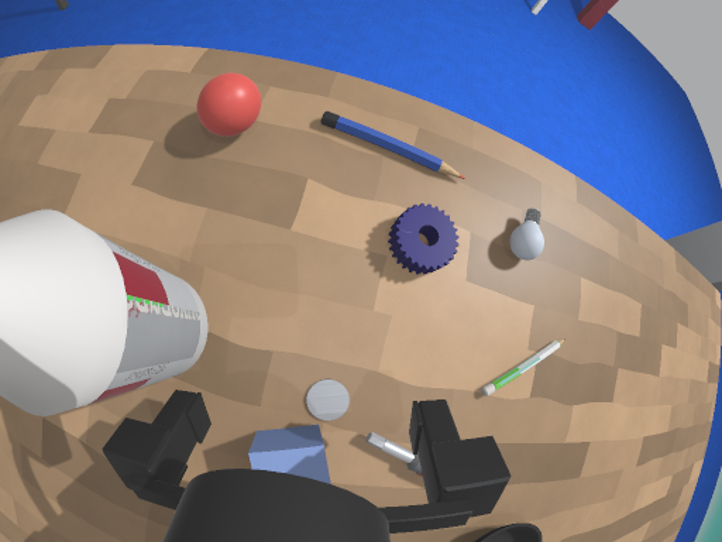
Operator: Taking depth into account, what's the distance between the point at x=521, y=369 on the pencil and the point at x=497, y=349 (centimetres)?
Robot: Estimated: 2.3 cm.
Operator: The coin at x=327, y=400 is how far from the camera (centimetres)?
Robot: 17.1 cm from the camera.
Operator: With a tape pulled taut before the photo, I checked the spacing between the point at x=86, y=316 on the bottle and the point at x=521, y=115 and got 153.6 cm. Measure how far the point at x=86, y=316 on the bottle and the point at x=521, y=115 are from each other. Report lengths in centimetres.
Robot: 153.6 cm
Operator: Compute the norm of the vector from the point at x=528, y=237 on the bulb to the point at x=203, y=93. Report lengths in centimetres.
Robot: I get 22.8 cm.
